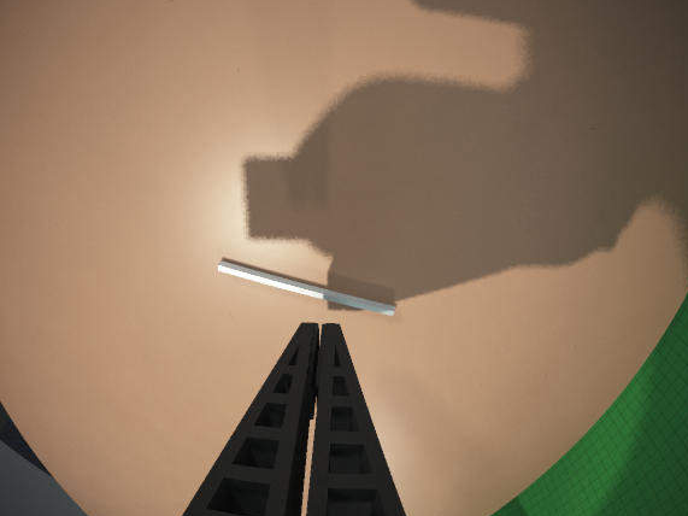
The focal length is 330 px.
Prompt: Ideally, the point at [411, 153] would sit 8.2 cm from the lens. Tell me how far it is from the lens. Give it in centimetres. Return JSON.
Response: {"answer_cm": 10.9}

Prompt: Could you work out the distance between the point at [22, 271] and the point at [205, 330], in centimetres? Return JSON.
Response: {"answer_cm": 13.3}

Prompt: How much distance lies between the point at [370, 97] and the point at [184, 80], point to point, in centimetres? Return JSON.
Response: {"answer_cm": 6.6}

